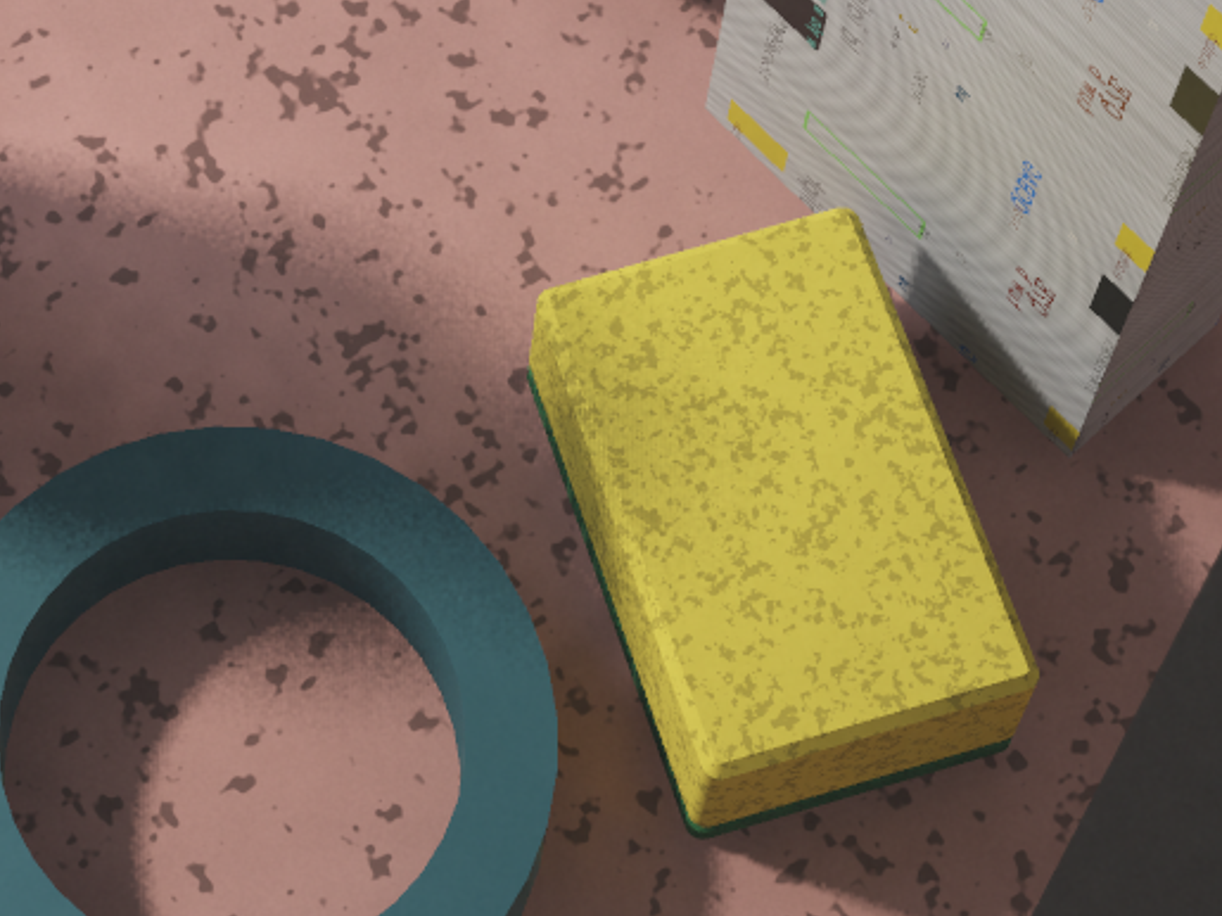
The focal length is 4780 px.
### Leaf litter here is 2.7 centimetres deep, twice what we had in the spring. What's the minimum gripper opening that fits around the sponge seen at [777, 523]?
about 6.2 centimetres

